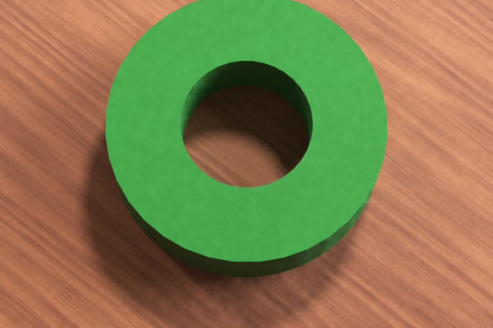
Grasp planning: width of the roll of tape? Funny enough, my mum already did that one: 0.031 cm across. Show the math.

0.031 cm can't be right, so I'll go by the picture.
Depth ≈ 34.8 cm
Edges: (112, 85), (375, 181)
Span in pixels = √((375 - 112)² + (181 - 85)²) = 280 px
Focal length ≈ 1450 px
Physical span = depth × span in pixels / focal length = 34.8 × 280 / 1450 = 6.7 cm
